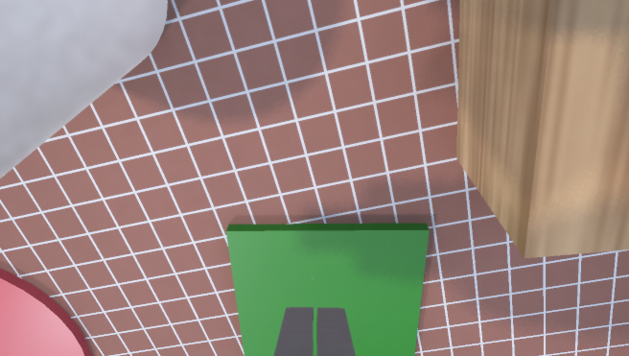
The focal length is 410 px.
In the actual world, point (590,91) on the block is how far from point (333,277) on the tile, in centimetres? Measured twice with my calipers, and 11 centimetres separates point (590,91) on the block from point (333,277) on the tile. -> 11 centimetres
